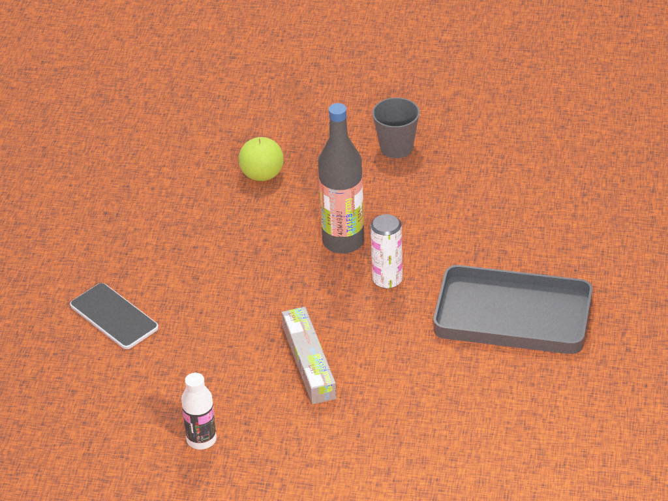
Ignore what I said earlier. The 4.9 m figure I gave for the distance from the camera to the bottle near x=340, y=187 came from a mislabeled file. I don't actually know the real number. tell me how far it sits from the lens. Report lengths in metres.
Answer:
3.6 m
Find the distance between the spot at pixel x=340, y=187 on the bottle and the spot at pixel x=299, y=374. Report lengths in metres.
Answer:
0.34 m
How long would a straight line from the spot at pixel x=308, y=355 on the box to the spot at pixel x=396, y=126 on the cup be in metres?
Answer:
0.63 m
